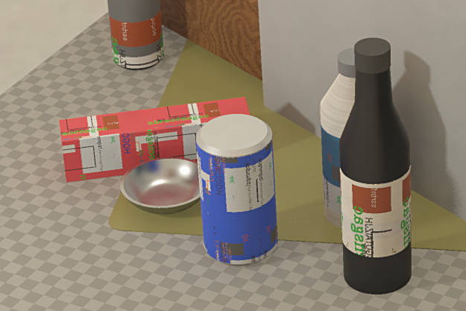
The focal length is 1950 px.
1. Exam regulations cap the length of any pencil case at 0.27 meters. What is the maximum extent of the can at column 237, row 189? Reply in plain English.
The overall length of the can at column 237, row 189 works out to 0.13 meters.
